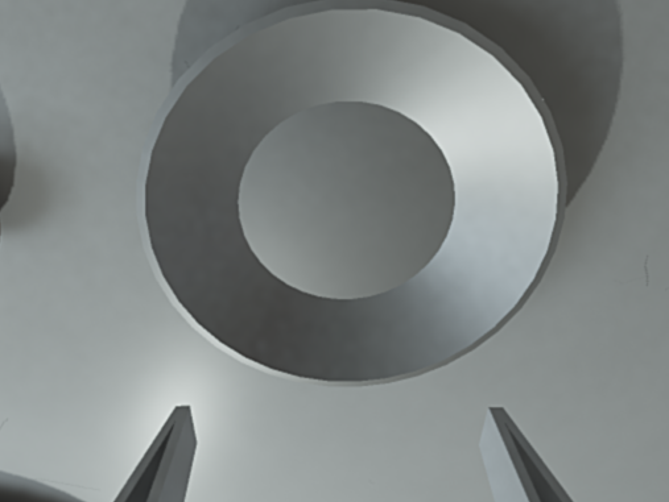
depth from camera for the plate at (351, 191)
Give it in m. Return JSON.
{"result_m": 0.19}
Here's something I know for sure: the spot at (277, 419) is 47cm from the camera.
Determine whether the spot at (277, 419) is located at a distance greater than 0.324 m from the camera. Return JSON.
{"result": true}
